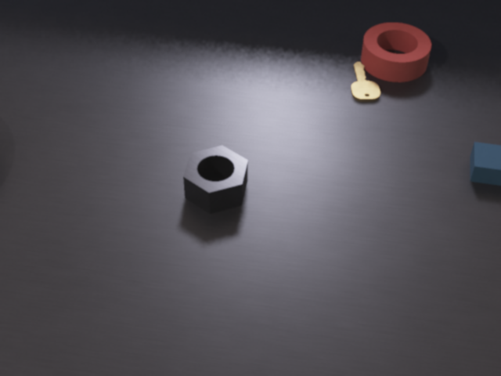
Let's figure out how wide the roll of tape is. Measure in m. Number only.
0.051
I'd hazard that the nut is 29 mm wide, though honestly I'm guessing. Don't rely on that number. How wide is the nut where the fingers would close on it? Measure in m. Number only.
0.041
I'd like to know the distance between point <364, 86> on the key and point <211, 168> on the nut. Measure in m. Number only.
0.148
